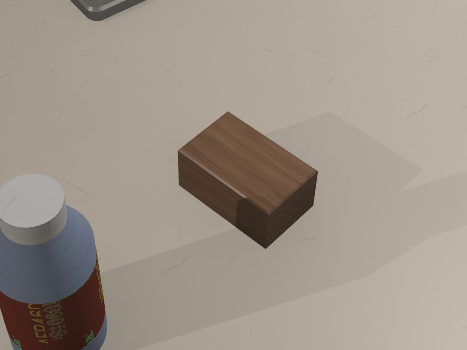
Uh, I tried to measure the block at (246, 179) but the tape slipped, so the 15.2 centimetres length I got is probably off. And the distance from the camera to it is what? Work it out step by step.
True size: about 7.6 cm
Edges: (194, 138), (300, 216)
Size in pixels = sqrt((300 - 194)^2 + (216 - 138)^2) = 132 px
Focal length: about 940 px
Distance from the camera = focal length * true size / size in pixels = 940 * 7.6 / 132 = 54.1 cm
